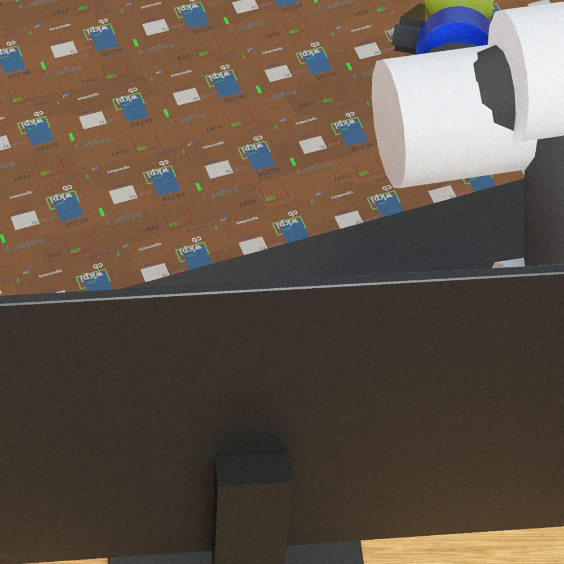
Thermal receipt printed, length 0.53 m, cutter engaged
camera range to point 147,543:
1.59 m
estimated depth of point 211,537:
1.59 m
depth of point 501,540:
1.77 m
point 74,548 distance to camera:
1.58 m
